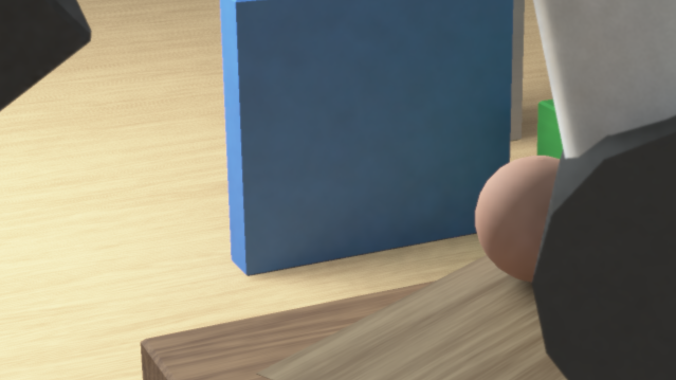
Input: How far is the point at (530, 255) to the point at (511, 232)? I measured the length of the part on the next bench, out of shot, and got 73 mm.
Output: 13 mm
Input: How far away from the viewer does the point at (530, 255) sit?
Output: 626 mm
